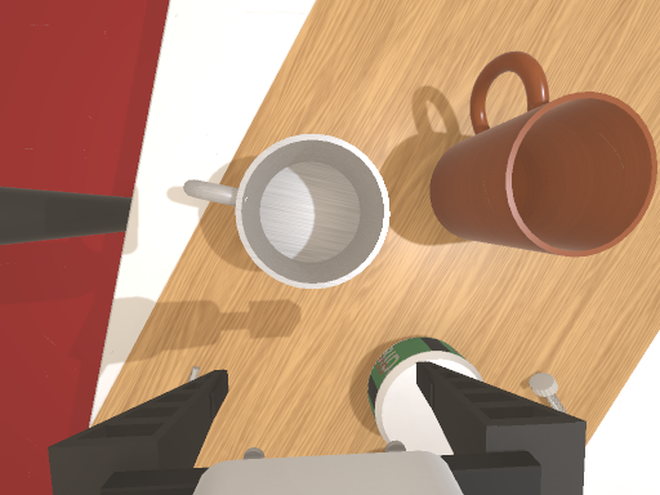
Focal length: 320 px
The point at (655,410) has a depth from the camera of 0.289 m.
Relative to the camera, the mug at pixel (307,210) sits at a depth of 0.237 m.
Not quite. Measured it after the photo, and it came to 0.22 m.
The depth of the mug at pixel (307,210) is 0.22 m.
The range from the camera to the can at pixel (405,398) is 0.21 m.
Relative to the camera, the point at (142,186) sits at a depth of 0.215 m.
